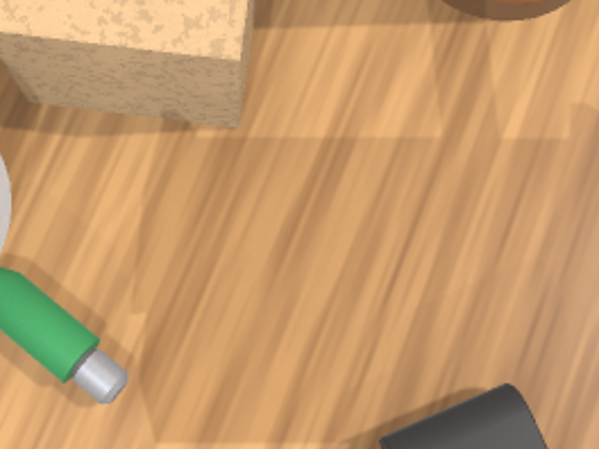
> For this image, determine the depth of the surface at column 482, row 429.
28 cm
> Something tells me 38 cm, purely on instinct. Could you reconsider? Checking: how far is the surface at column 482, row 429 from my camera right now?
28 cm
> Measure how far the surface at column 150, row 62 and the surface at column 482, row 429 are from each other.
13.3 cm
